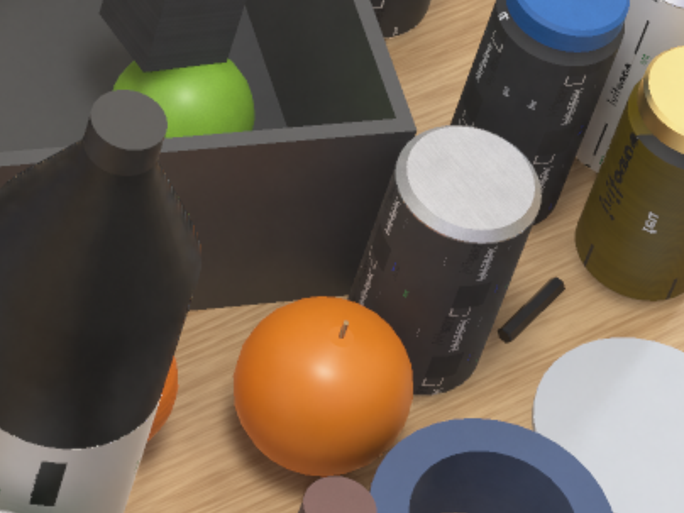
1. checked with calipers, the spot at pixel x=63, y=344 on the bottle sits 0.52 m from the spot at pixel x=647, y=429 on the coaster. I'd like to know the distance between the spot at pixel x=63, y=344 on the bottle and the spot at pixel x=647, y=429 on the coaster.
That's given as 0.52 m.
